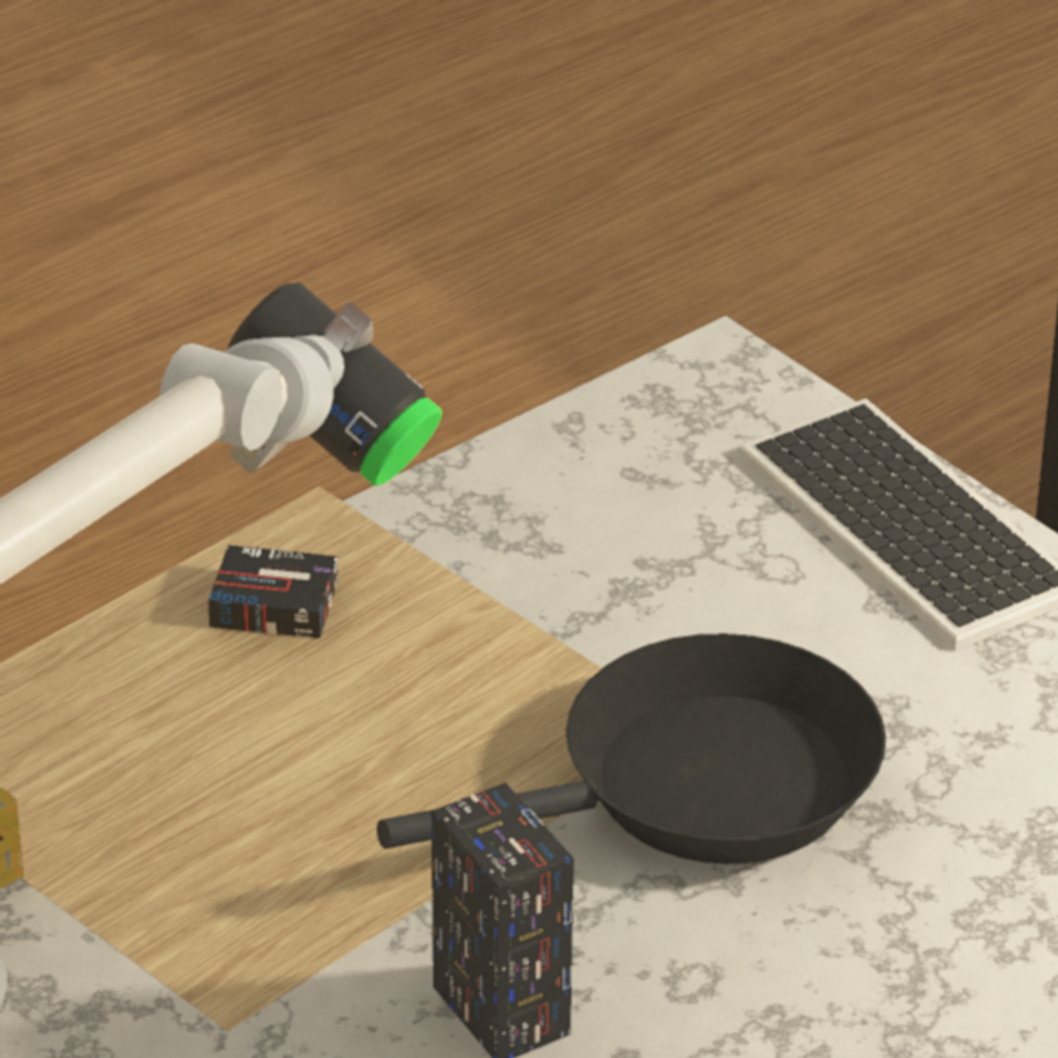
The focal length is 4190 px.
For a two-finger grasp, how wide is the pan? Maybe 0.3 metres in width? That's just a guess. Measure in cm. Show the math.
Distance from the camera ≈ 315.2 cm
Endpoints: (573, 705), (867, 787)
Apparent size = √((867 - 573)² + (787 - 705)²) = 305 px
Actual size = distance from the camera × apparent size / focal length = 315.2 × 305 / 4190 = 22.9 cm
